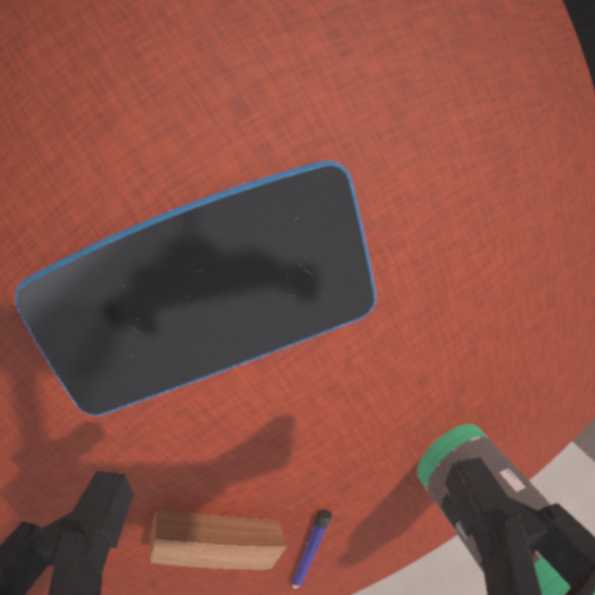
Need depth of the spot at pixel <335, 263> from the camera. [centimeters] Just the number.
14.5
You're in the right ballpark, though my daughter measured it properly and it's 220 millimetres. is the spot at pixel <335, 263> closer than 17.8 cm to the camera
No
